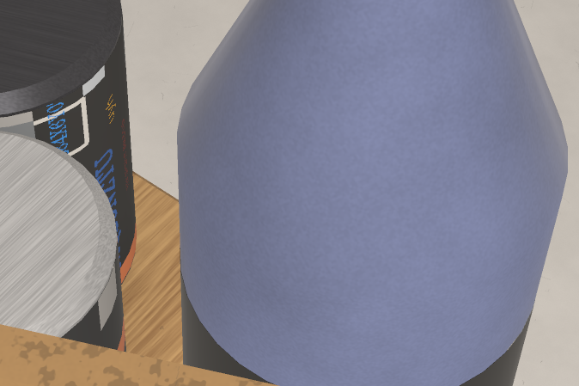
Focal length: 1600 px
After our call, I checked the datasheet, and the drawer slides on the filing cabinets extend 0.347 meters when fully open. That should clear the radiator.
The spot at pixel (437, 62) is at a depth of 0.267 meters.
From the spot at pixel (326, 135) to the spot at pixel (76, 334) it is 0.129 meters.
